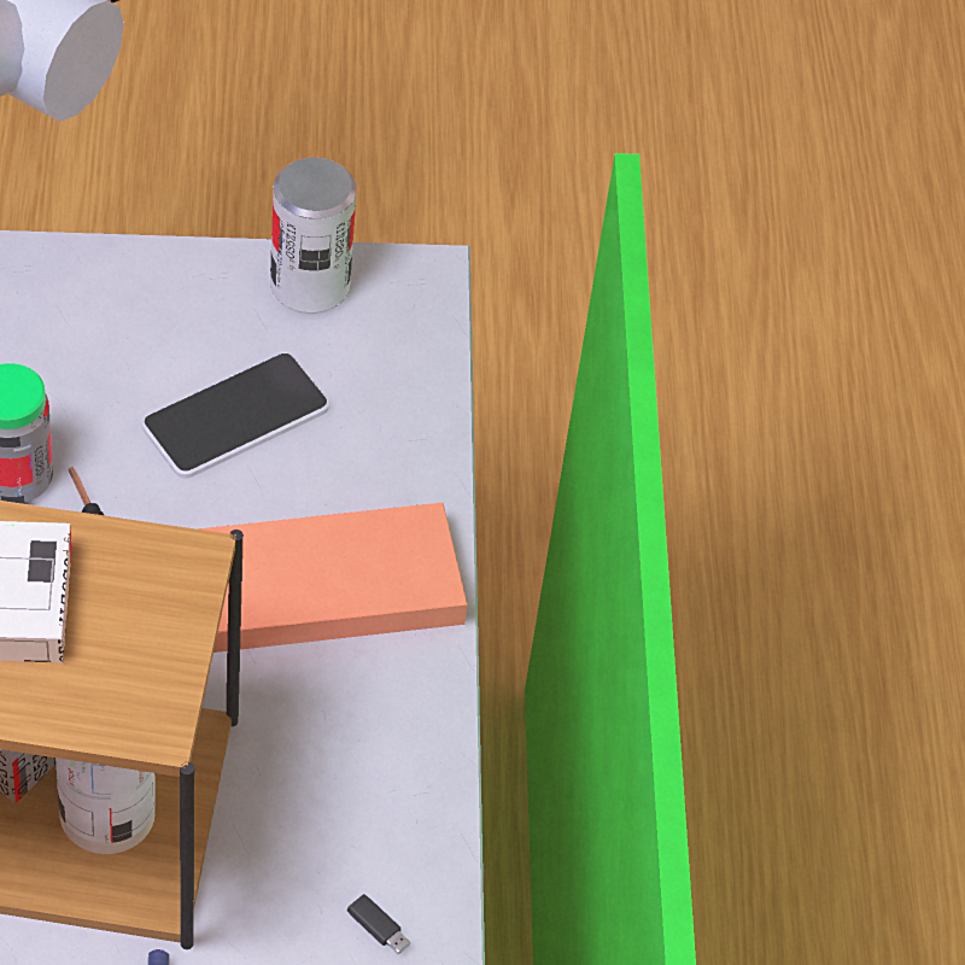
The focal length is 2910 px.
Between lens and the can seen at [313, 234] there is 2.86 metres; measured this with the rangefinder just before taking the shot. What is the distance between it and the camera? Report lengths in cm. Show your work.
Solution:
Depth = 286.0 cm (given)
No estimate is needed, so the answer is 286.0 cm.
